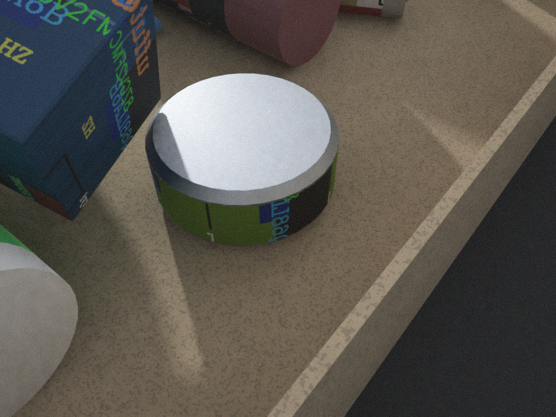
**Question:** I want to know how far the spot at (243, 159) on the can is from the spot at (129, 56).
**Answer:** about 58 mm

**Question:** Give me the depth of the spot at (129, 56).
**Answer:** about 180 mm

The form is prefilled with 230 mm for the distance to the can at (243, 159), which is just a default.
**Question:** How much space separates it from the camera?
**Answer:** about 211 mm

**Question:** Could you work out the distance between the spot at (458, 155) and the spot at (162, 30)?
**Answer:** about 206 mm

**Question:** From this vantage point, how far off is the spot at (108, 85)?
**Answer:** about 176 mm

